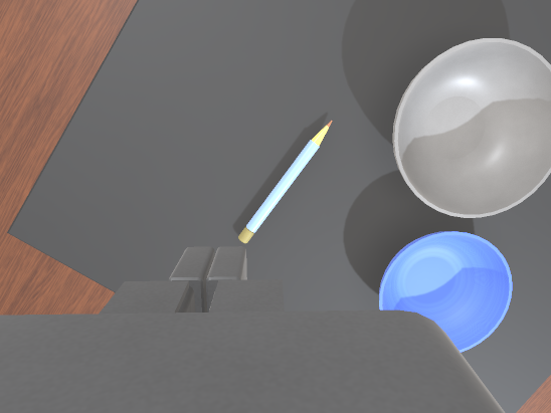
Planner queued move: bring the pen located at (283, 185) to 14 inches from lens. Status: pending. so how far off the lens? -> The range from the camera to the pen located at (283, 185) is 16.8 inches.
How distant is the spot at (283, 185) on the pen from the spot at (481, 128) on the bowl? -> The Euclidean distance from the spot at (481, 128) on the bowl to the spot at (283, 185) on the pen measures 7.7 inches.
